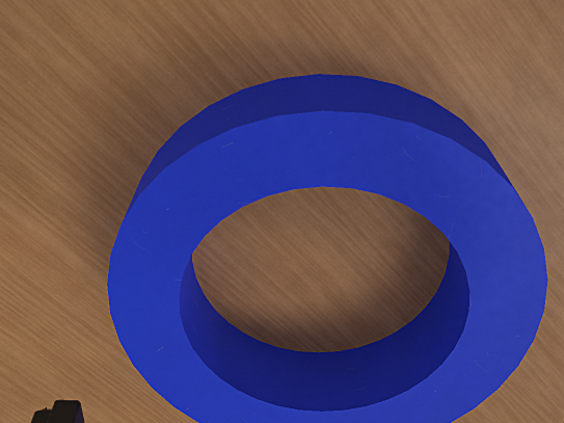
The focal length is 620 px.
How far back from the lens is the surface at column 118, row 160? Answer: 0.17 m
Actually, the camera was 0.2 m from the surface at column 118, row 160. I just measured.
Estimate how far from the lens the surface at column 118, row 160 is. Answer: 0.2 m
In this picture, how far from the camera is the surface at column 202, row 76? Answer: 0.18 m
